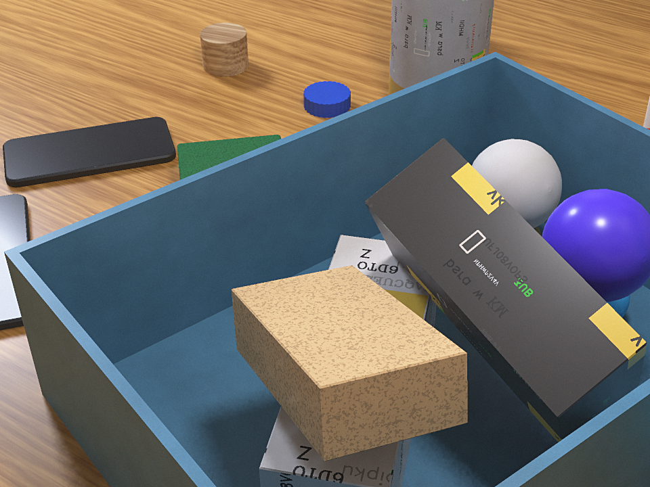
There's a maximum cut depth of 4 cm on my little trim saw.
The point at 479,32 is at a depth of 84.2 cm.
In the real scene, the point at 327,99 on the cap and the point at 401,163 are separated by 19.3 cm, point to point.
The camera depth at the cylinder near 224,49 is 96.2 cm.
